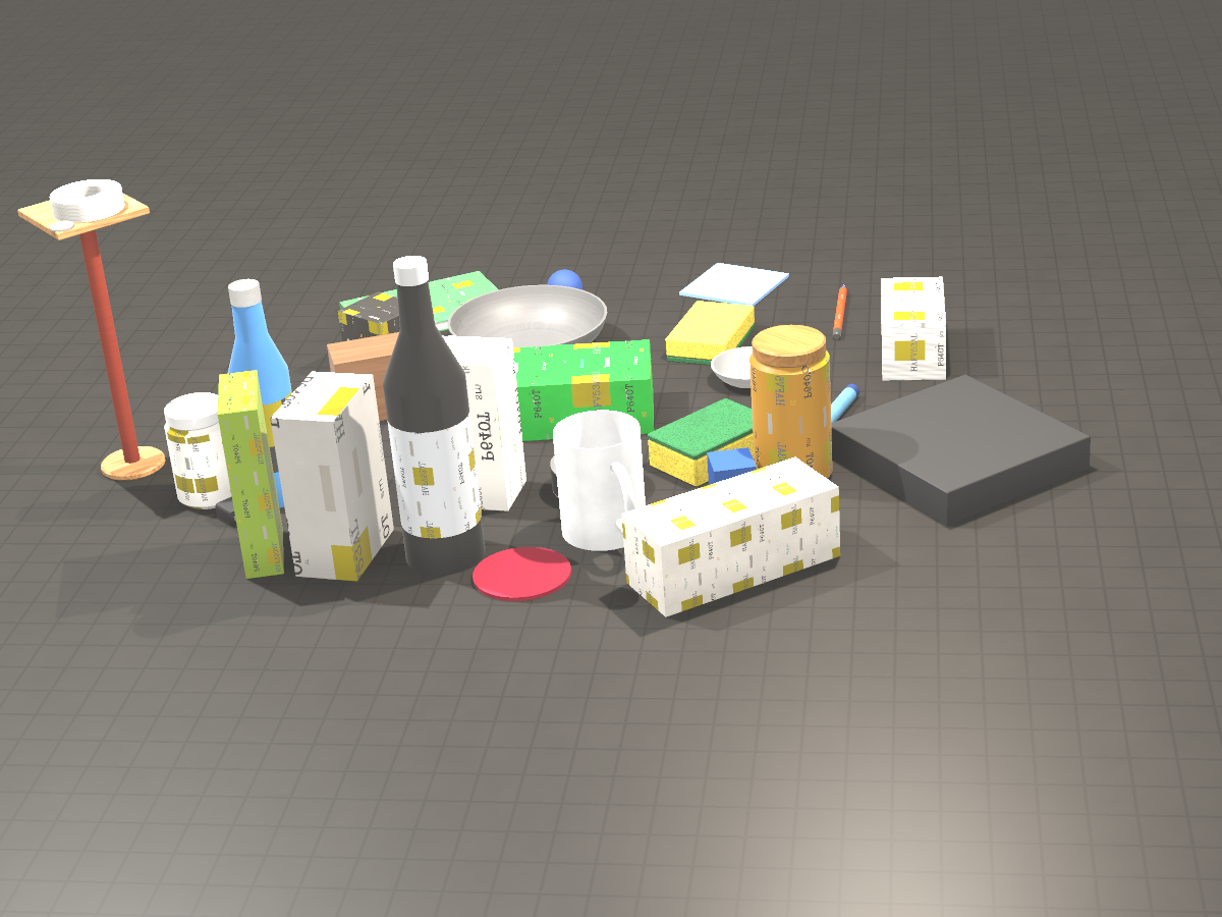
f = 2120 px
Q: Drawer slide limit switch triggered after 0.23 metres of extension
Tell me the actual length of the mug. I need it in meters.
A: 0.14 metres
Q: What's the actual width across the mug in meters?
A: 0.08 metres
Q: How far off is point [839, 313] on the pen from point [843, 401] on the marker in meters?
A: 0.24 metres
